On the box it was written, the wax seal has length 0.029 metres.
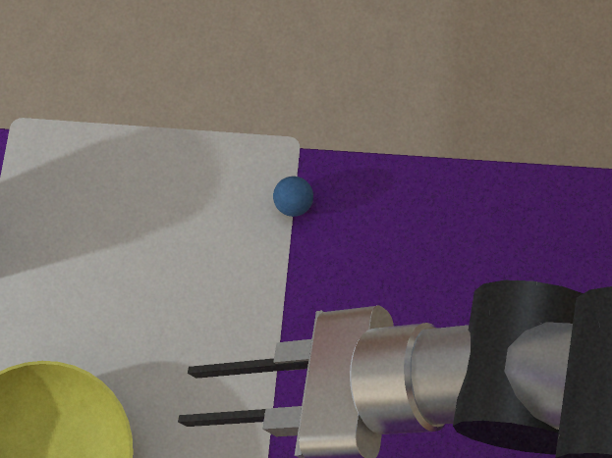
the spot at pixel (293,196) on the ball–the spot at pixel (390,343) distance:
0.39 metres
